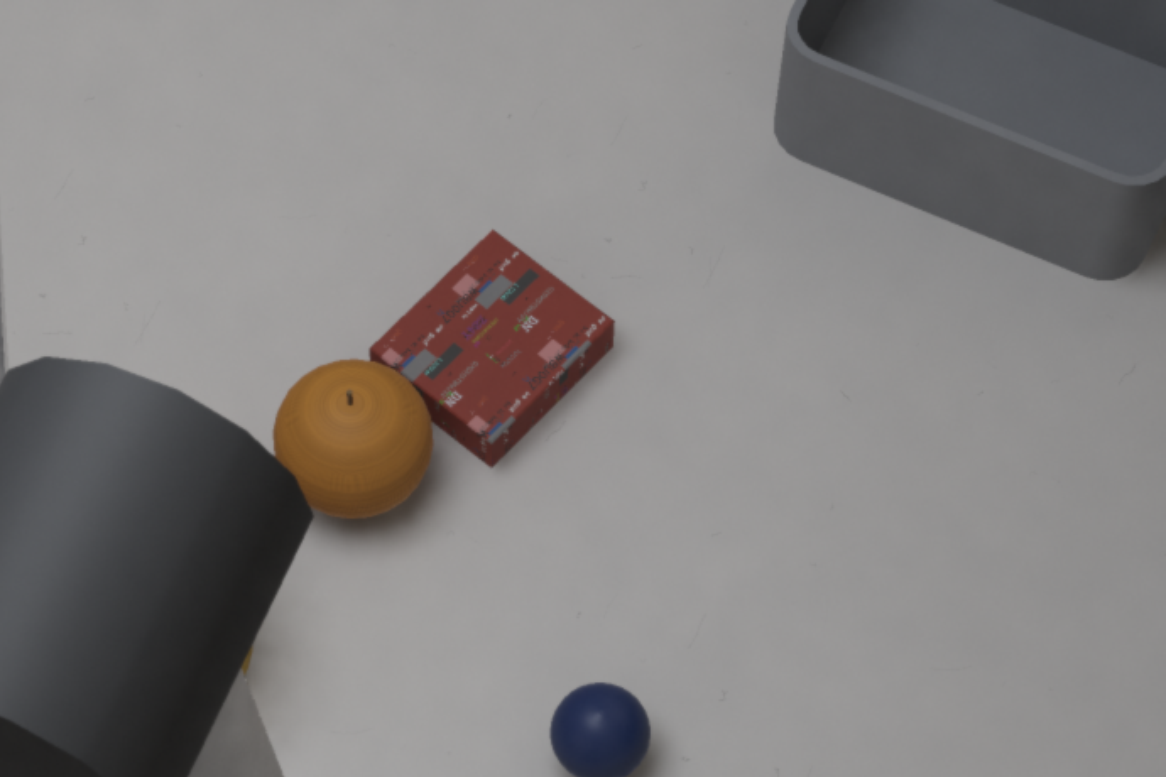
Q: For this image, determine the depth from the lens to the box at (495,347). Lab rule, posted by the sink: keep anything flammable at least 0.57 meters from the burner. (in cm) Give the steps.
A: Real span ≈ 8.6 cm
Edges: (428, 410), (558, 280)
Span in pixels = √((558 - 428)² + (410 - 280)²) = 184 px
Focal length ≈ 3410 px
Depth = focal length · real span / span in pixels = 3410 · 8.6 / 184 = 159.4 cm
